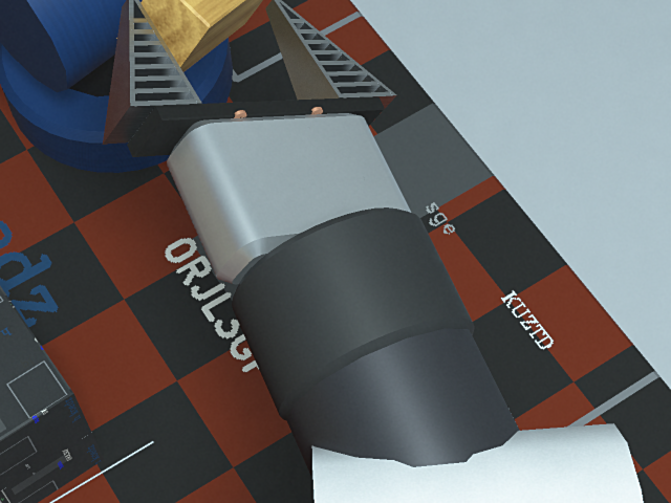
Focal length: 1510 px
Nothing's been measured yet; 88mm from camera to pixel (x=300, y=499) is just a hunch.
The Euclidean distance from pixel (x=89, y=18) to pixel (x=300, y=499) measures 228mm.
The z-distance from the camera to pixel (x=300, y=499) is 662mm.
